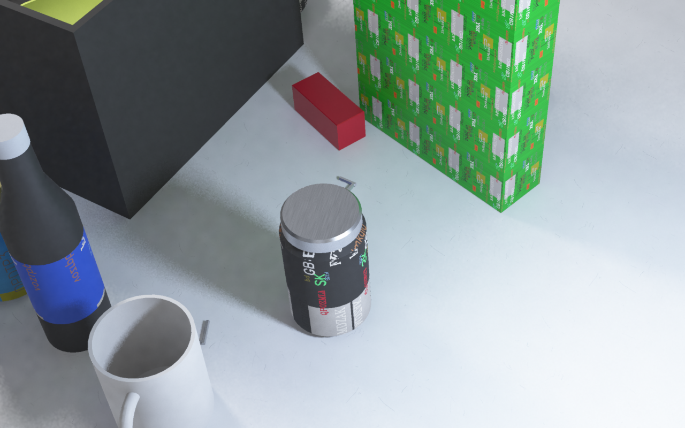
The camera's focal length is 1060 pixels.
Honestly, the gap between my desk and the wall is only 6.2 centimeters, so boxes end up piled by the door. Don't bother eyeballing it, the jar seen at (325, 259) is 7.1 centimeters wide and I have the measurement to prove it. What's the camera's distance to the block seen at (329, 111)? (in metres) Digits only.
1.096
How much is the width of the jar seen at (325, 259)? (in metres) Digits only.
0.071
